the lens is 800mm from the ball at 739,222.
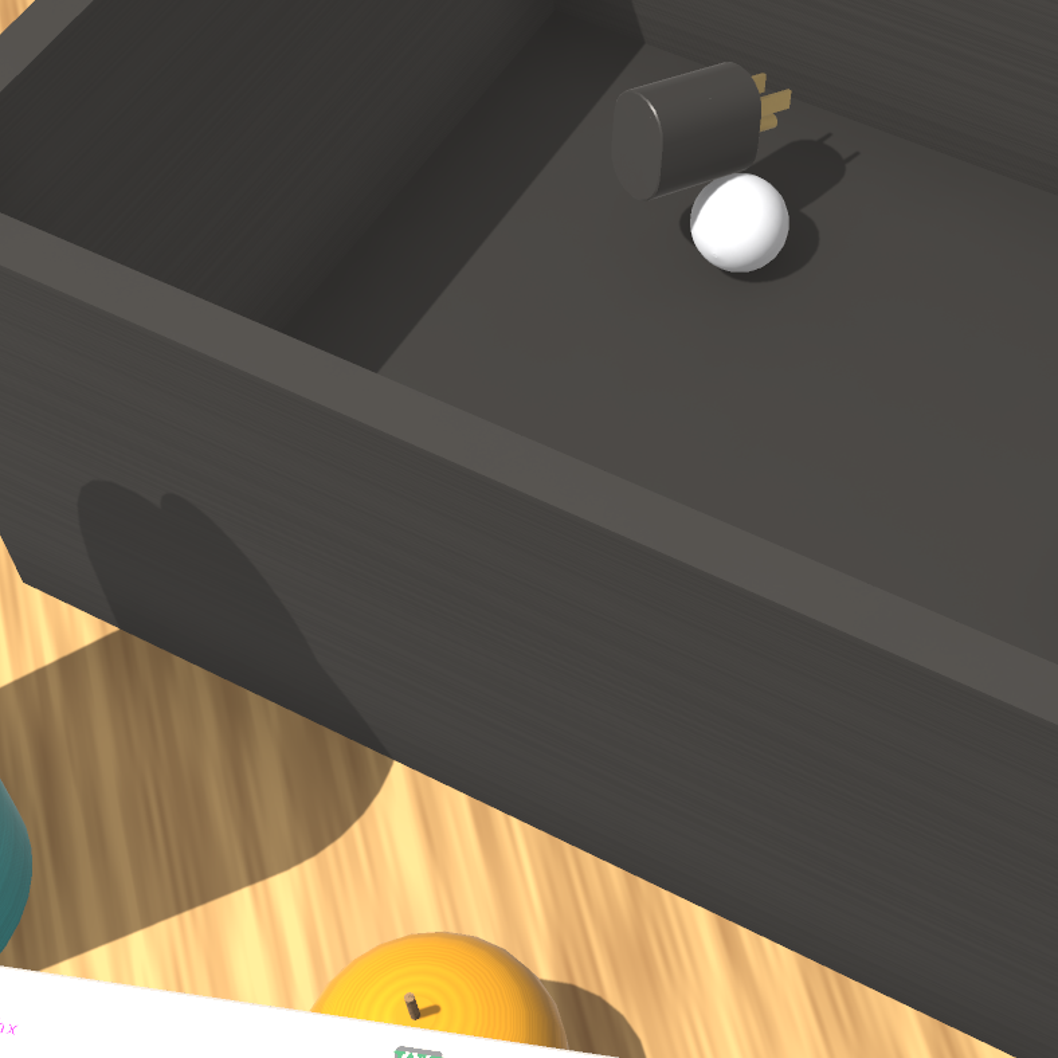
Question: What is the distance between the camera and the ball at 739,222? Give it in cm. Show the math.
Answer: Distance ~ 80.0 cm (as stated)
So the depth is 80.0 cm.
